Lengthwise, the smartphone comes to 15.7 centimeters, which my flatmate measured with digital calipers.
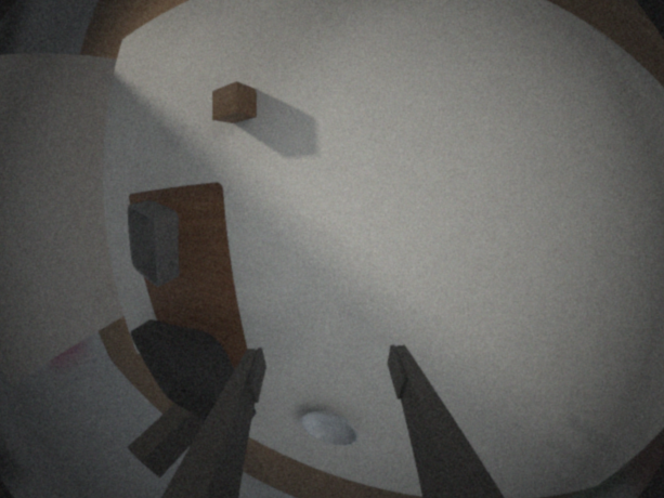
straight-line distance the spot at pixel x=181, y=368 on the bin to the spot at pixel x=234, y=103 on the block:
57.5 centimeters
